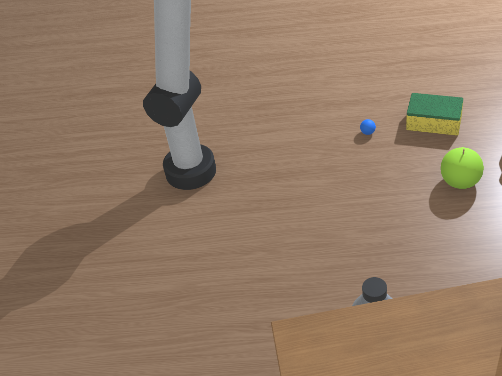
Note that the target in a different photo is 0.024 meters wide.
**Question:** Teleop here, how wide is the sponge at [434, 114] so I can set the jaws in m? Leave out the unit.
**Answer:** 0.09

